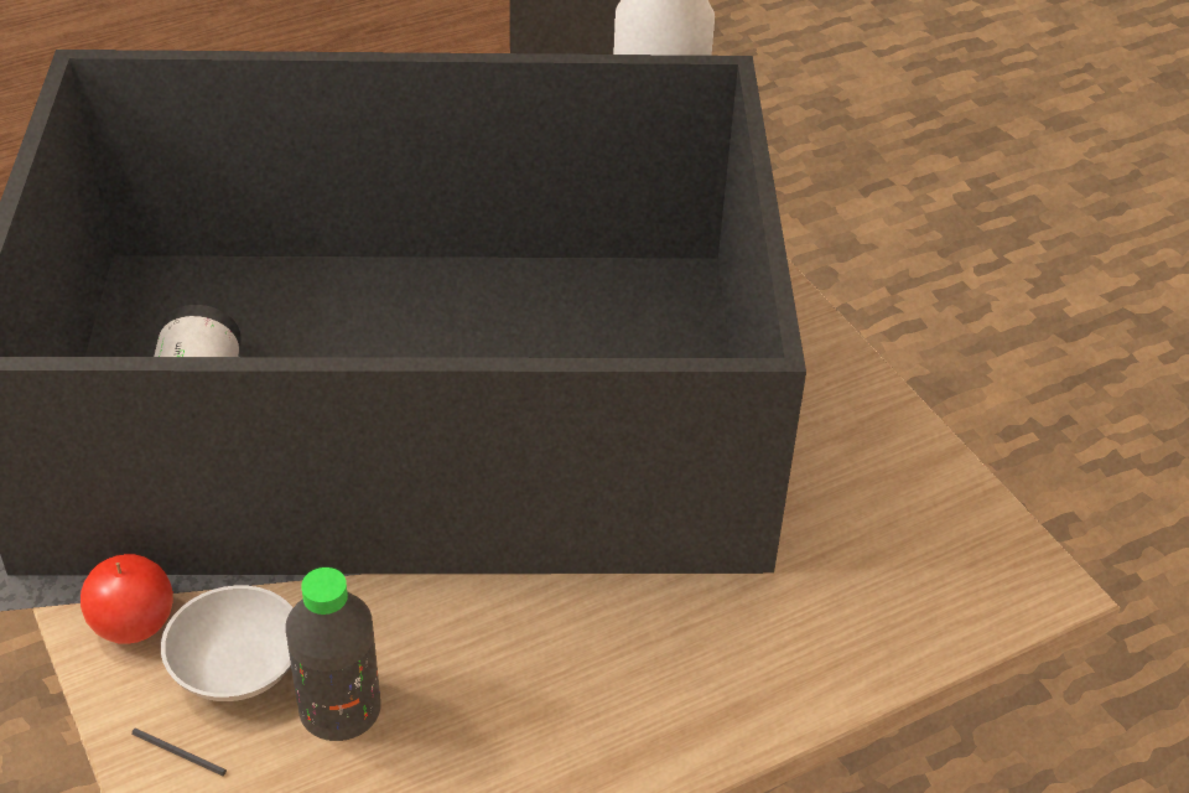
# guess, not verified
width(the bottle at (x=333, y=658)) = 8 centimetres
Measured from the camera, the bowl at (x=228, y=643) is 126.1 centimetres away.
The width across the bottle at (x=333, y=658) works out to 5.7 centimetres.
